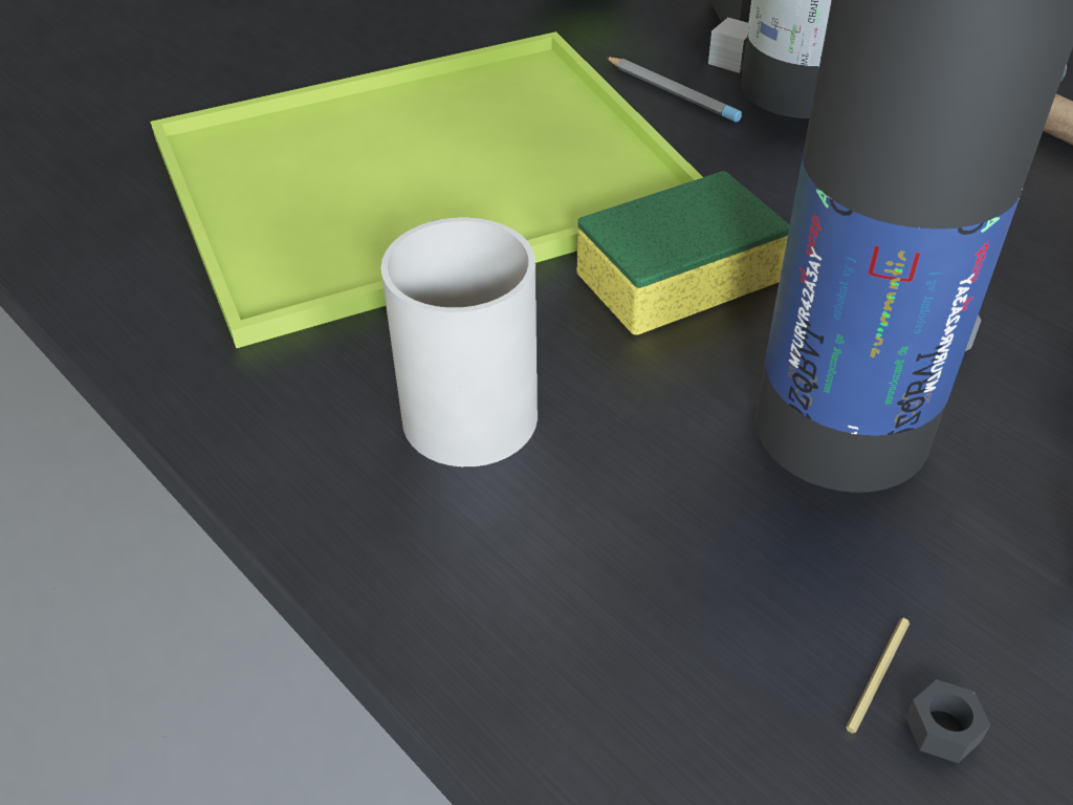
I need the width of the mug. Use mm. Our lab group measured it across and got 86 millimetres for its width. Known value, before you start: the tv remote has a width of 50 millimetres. 86 millimetres
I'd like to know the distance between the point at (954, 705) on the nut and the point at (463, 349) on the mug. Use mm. 324 millimetres
